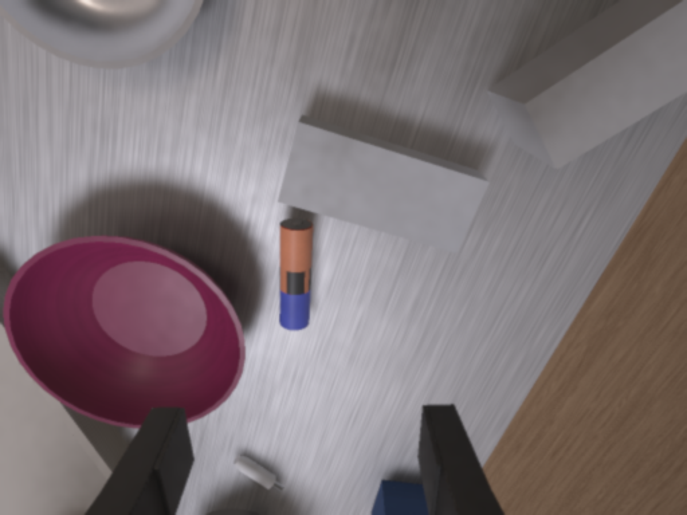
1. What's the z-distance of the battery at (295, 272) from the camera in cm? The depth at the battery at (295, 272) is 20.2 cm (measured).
20.2 cm.
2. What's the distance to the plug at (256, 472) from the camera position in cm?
27.1 cm.
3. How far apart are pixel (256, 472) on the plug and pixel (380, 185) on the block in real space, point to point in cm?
19.5 cm.
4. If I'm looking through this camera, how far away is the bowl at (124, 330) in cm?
22.9 cm.
